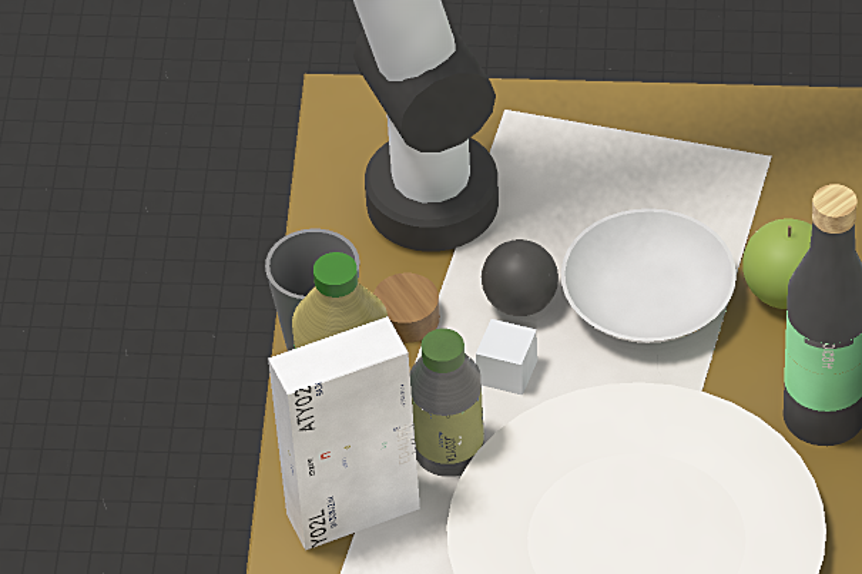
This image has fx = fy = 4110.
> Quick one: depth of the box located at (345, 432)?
2.82 metres.
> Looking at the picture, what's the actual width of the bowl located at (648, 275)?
0.13 metres.
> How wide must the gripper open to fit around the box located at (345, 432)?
0.09 metres.
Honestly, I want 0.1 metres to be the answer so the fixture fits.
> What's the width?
0.09 metres.
